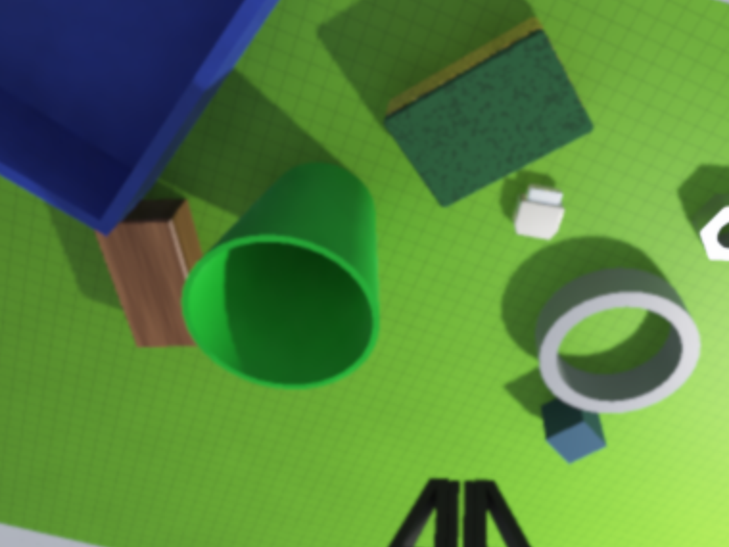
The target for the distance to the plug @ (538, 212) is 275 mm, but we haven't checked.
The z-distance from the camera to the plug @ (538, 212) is 335 mm.
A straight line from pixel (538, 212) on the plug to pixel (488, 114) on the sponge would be 74 mm long.
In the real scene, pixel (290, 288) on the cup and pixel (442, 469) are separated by 211 mm, point to point.
